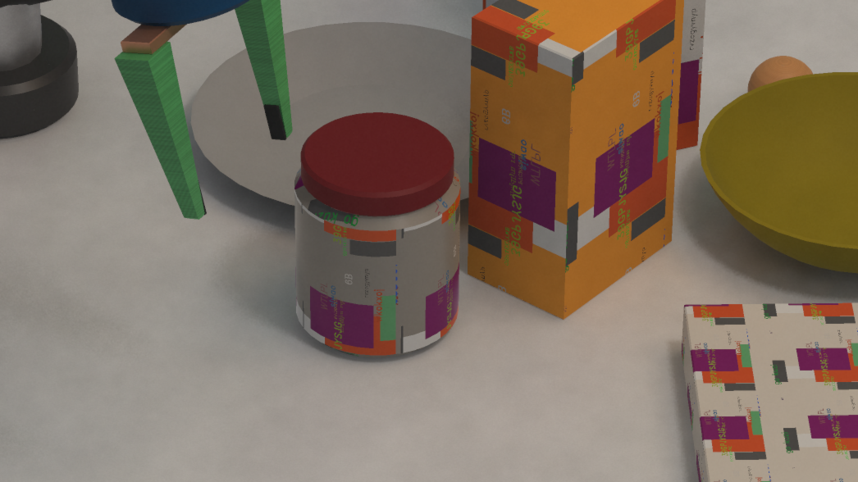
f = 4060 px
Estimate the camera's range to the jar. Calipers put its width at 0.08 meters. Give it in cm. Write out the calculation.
True span = 8.0 cm, as given
Endpoints: (295, 235), (458, 235)
Apparent span = 458 − 295 = 163 px
Depth = focal length × true span / apparent span = 4060 × 8.0 / 163 = 199.3 cm
